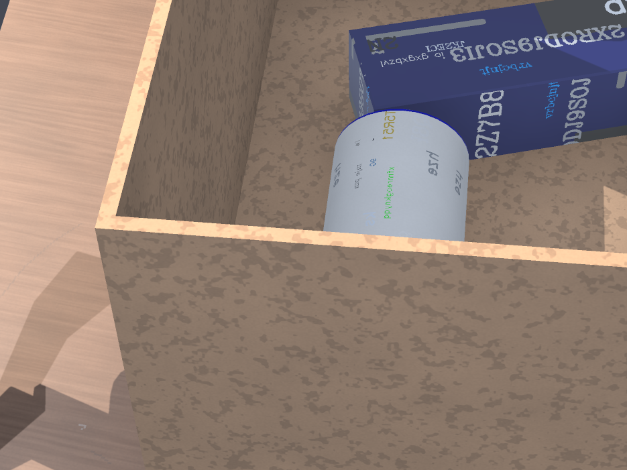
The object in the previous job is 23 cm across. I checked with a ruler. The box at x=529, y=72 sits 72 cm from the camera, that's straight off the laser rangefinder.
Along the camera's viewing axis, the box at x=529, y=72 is 72 cm out.
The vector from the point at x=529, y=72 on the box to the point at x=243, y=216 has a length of 15.8 cm.
